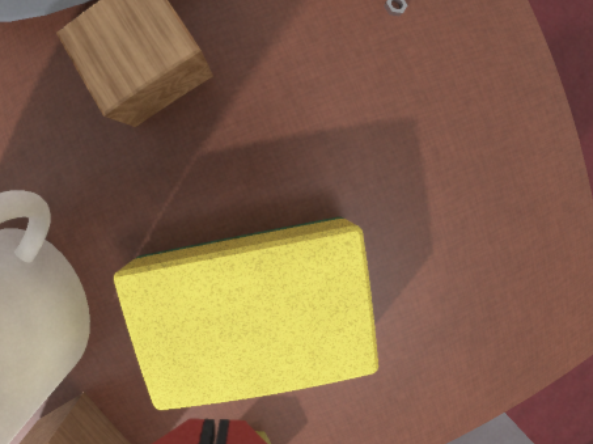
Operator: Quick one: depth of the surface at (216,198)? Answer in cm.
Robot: 18.5 cm
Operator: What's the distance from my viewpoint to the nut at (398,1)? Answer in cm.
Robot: 17.8 cm
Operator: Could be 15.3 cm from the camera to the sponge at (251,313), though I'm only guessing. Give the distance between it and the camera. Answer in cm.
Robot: 15.8 cm
